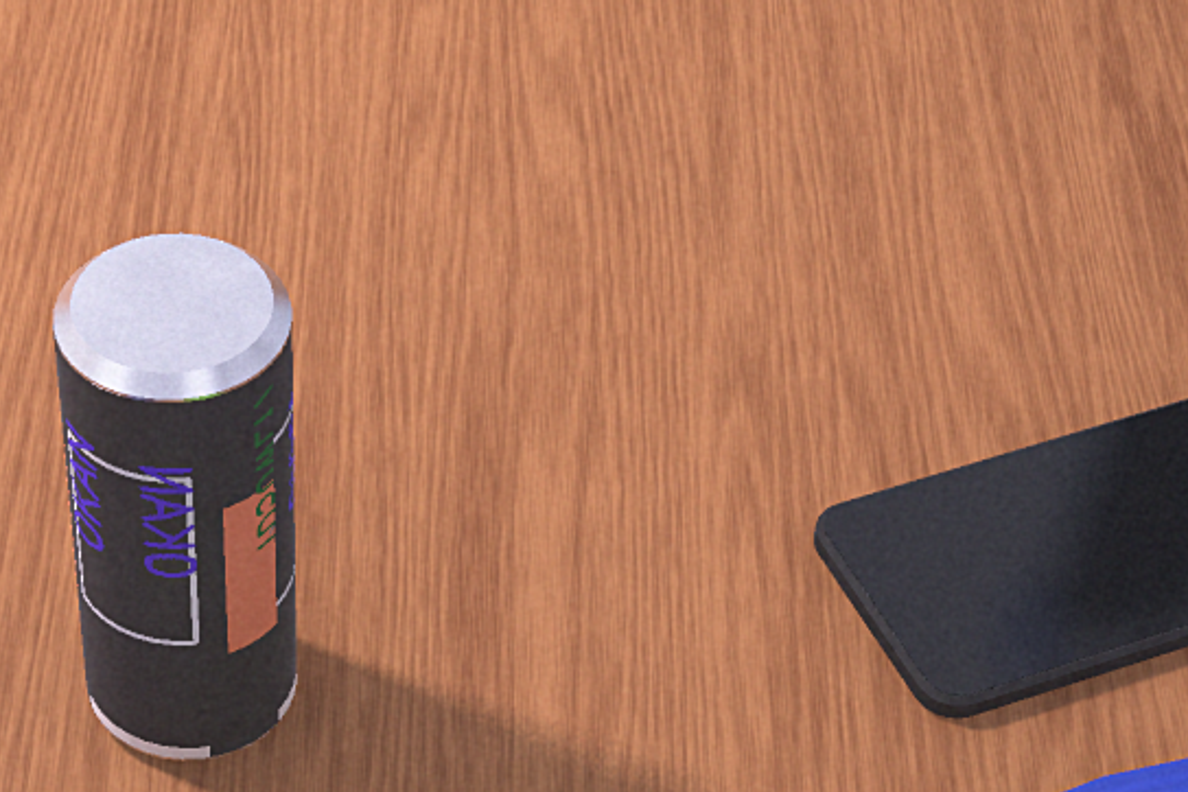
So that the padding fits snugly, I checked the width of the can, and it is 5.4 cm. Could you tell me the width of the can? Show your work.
Actual size ≈ 5.4 cm (given)
So the width is 5.4 cm.
